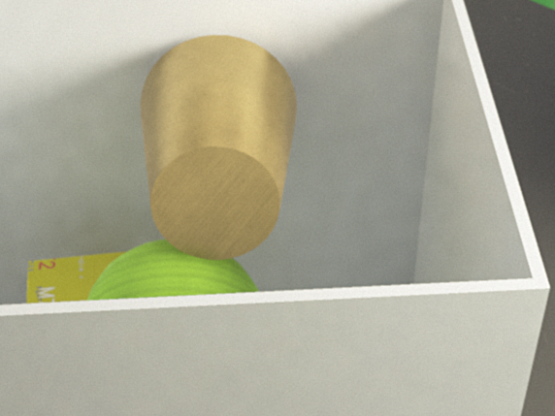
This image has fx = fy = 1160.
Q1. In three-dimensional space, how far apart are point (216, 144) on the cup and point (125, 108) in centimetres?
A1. 12.4 cm or so.

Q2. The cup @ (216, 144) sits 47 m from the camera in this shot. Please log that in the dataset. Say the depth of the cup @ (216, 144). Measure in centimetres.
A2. Roughly 47.4 cm. The 47 m figure must have the wrong number or unit.

